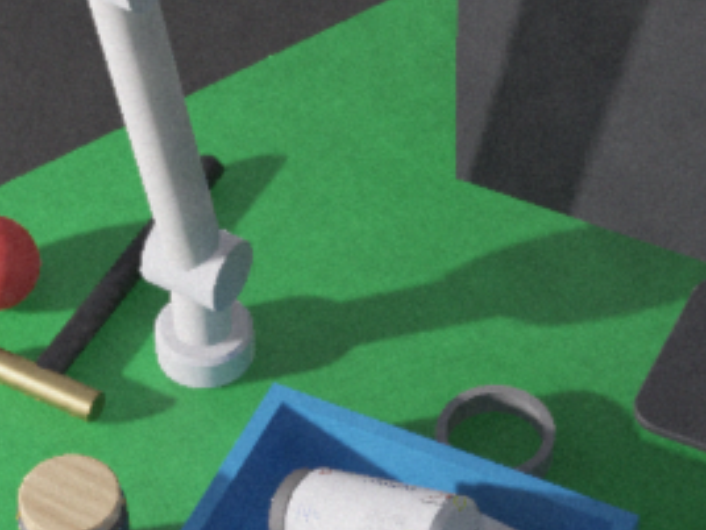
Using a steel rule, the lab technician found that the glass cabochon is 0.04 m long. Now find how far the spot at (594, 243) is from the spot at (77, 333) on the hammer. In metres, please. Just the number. 0.43
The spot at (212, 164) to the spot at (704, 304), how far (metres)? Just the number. 0.43
